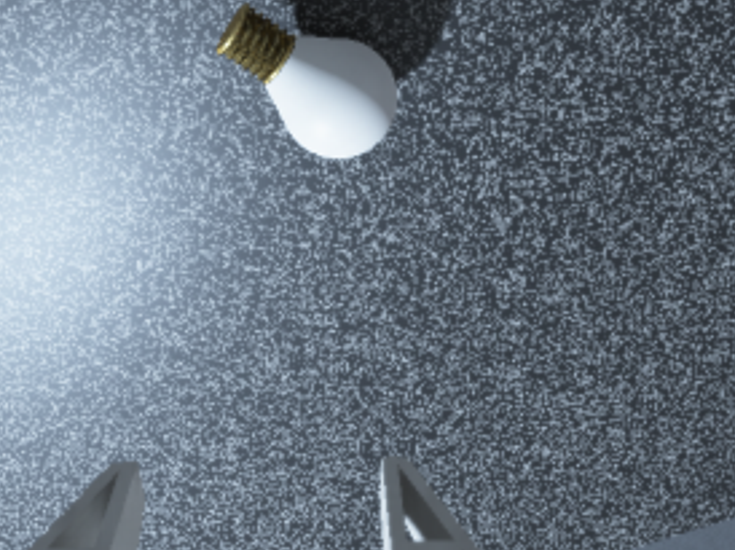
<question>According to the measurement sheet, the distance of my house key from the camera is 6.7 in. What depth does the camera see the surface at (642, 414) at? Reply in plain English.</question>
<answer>The depth of the surface at (642, 414) is 14.5 in.</answer>
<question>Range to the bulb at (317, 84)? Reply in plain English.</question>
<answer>The distance between the lens and the bulb at (317, 84) is 9.1 in.</answer>
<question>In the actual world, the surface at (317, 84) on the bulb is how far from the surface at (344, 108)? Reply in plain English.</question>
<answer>A straight line from the surface at (317, 84) on the bulb to the surface at (344, 108) would be 0.4 in long.</answer>
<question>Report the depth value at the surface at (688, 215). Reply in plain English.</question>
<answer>The camera is separated from the surface at (688, 215) by 11.9 in.</answer>
